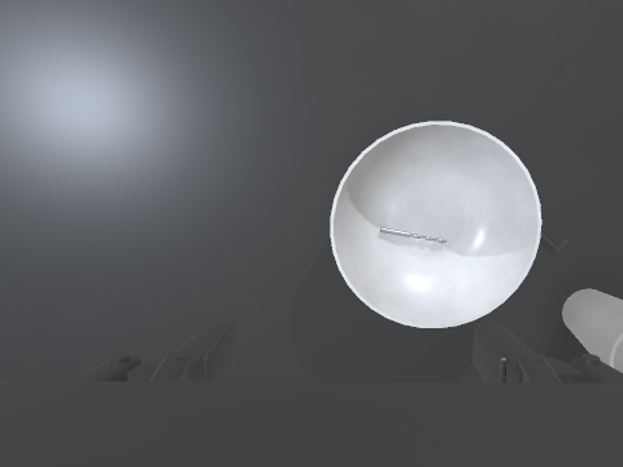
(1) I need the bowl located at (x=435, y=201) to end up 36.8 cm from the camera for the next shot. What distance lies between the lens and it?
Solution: 43.5 cm
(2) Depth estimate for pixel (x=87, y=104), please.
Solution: 45.6 cm
